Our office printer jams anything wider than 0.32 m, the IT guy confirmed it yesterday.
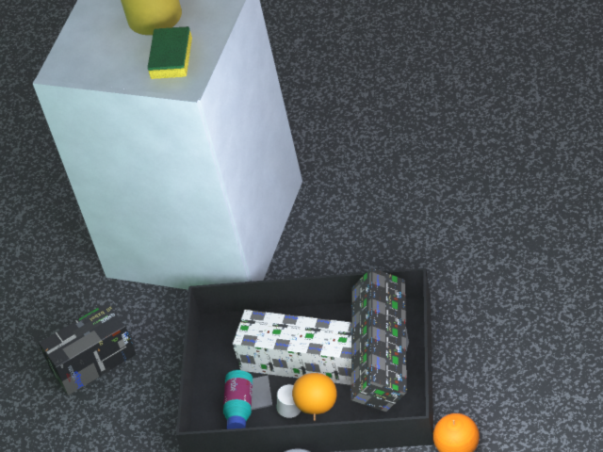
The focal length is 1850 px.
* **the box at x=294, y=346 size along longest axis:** 0.19 m
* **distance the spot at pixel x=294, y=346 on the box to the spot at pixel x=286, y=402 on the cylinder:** 0.1 m
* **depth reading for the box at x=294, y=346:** 2.99 m
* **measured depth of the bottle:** 2.97 m
